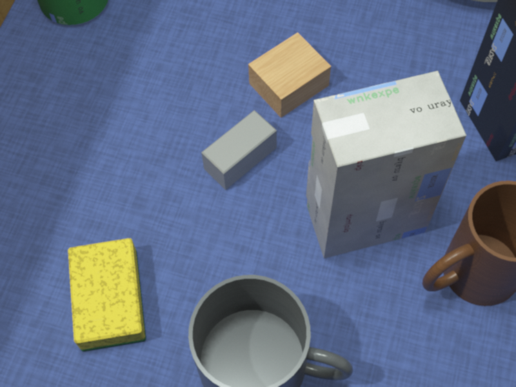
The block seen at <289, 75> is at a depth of 77 cm.
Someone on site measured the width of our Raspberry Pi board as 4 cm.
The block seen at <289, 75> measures 7 cm across.
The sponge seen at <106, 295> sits 68 cm from the camera.
